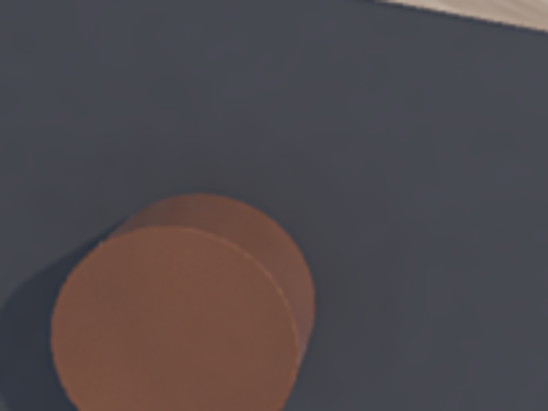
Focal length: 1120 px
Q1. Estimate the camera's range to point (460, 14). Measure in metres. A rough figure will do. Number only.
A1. 0.25

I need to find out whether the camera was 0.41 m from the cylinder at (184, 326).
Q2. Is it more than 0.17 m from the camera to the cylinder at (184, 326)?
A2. Yes.

